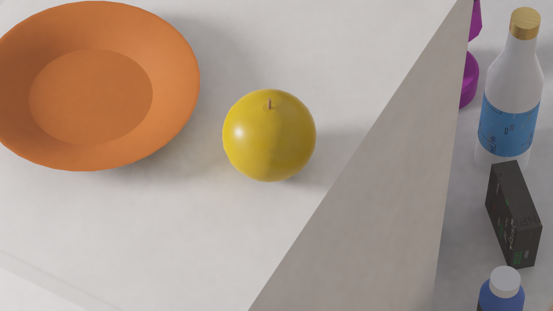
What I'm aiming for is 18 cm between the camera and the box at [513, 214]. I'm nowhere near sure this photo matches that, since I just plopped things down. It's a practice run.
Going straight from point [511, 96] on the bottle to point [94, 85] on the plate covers 62 cm.
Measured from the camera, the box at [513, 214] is 180 cm away.
